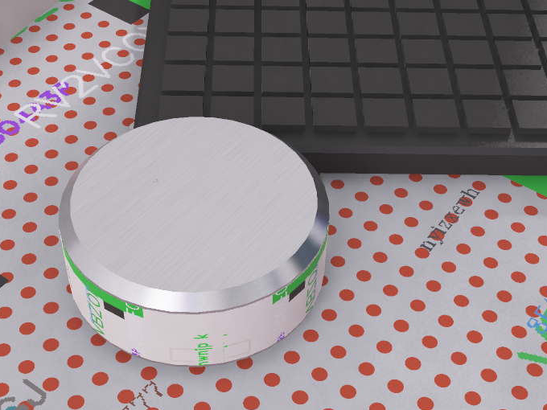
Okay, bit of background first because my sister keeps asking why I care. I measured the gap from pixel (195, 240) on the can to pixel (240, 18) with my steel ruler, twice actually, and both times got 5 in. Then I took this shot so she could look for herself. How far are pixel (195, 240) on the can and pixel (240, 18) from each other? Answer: Taking depth into account, pixel (195, 240) on the can and pixel (240, 18) are 5 in apart.
